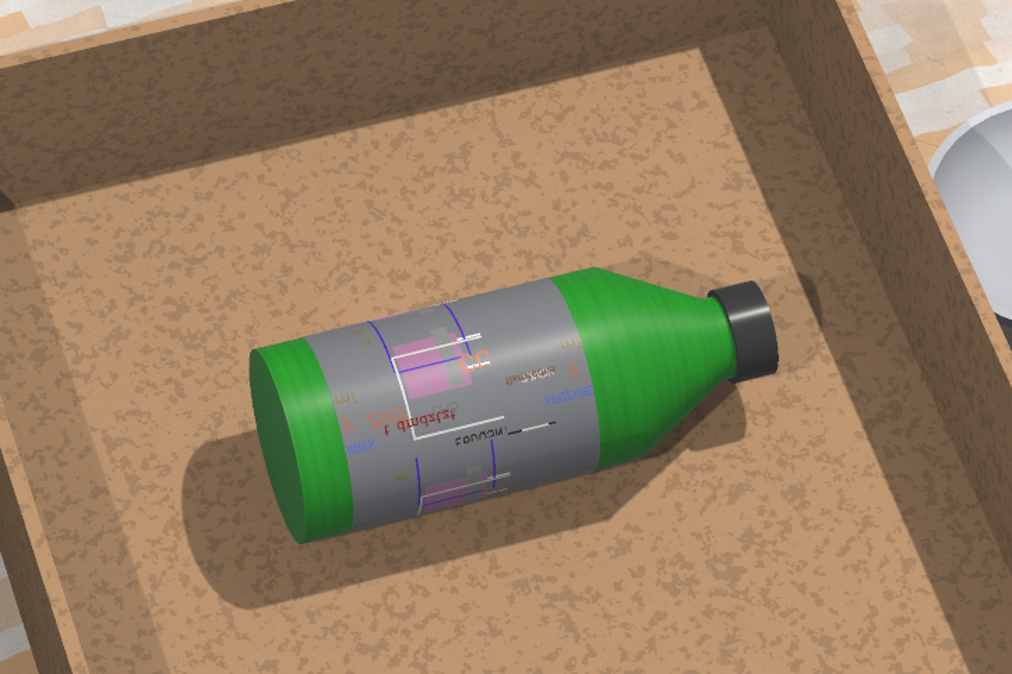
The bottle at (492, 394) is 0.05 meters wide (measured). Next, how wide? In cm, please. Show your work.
Real size = 5.0 cm (given)
There's nothing to calculate: the width is 5.0 cm.
